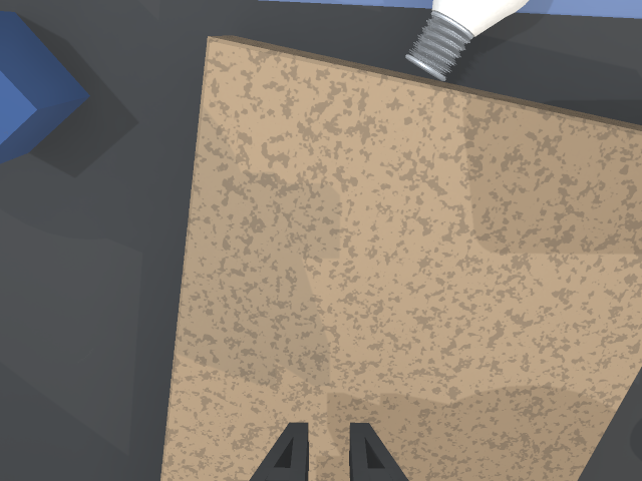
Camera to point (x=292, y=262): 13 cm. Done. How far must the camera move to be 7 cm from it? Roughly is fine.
6 cm
